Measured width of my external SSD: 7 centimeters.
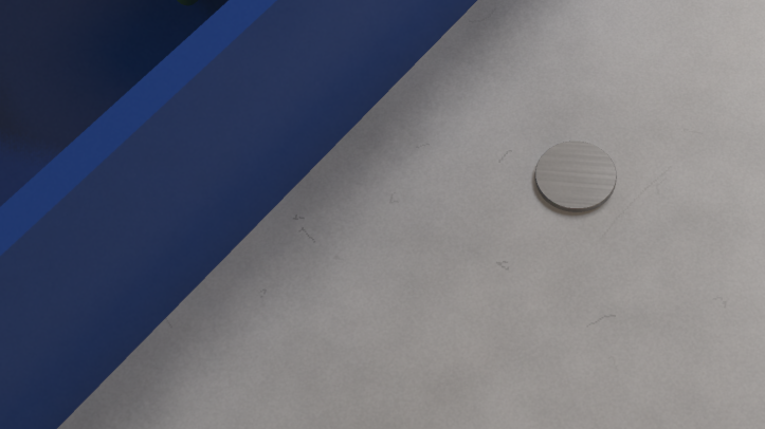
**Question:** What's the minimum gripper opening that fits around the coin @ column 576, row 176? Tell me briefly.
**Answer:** Probably around 2.3 centimeters.

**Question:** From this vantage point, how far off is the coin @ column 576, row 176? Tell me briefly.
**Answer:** Roughly 41 centimeters.

